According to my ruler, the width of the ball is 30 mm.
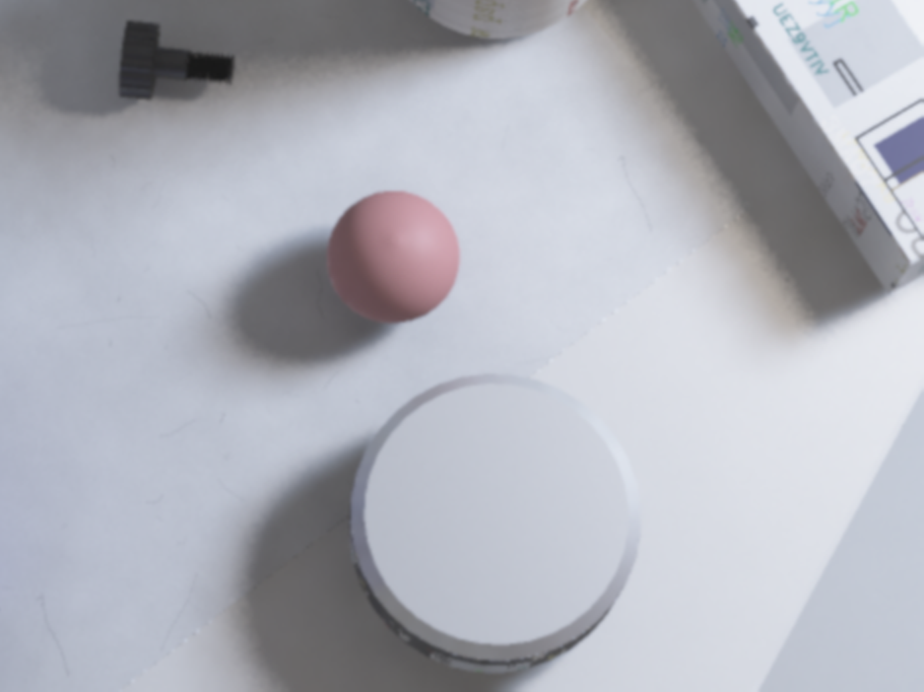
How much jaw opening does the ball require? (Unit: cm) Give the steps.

Real size = 3.0 cm, as given
Answer: 3.0 cm
